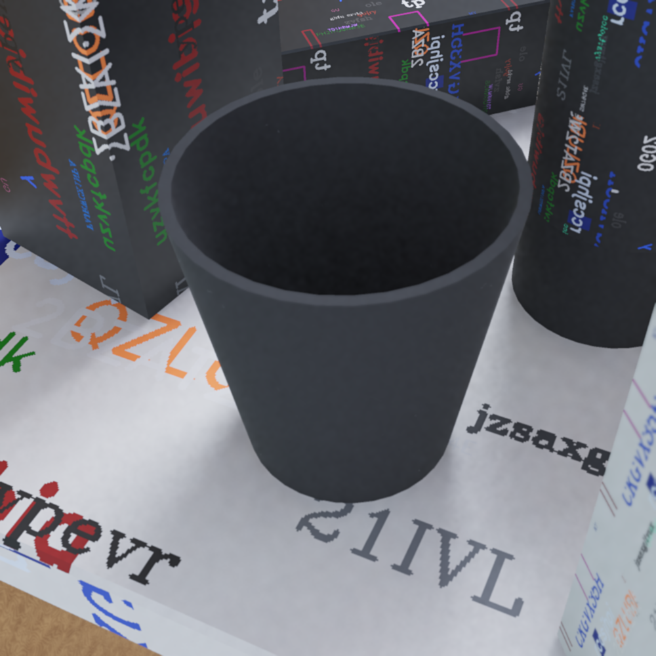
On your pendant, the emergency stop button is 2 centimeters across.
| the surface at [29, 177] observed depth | 30.7 centimeters. |
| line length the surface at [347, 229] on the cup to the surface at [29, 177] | 10.8 centimeters. |
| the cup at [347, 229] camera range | 27.6 centimeters. |
